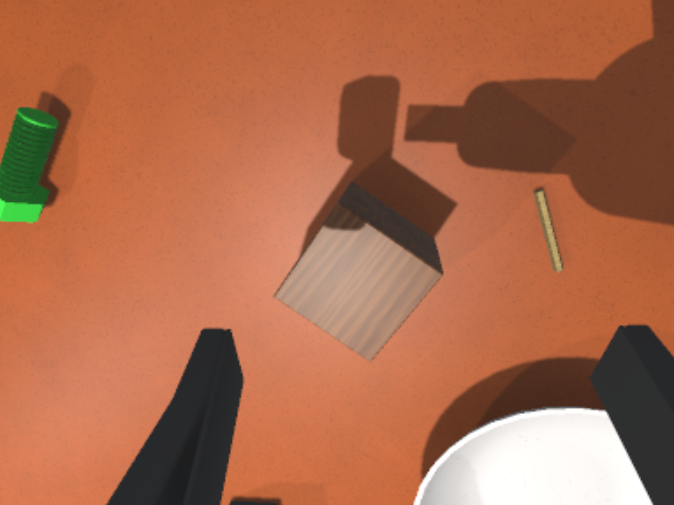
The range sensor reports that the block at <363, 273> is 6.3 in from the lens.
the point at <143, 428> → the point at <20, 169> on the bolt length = 6 in
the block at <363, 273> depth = 6.3 in
